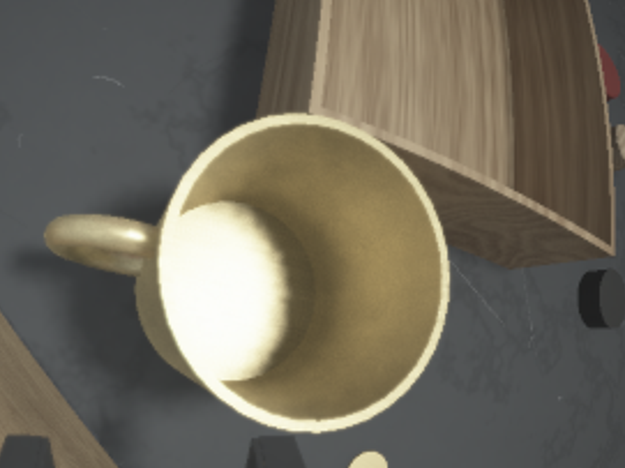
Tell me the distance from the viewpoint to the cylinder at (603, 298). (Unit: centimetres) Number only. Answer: 32.2
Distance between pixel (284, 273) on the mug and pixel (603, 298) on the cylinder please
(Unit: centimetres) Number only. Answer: 24
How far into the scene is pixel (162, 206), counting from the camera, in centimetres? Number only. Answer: 22.8
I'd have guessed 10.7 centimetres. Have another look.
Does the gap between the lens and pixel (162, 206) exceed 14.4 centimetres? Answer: Yes
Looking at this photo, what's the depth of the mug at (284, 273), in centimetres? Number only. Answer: 24.3
